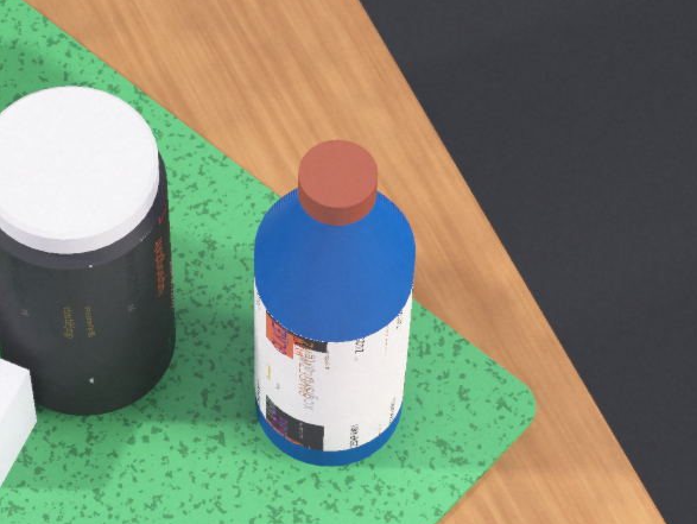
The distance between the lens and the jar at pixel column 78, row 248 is 1.12 metres.
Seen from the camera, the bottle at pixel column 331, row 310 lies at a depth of 1.12 metres.
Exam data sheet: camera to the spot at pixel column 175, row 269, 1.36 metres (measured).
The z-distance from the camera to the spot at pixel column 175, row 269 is 1.36 metres.
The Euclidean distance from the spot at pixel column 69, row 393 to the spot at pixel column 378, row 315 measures 0.17 metres.
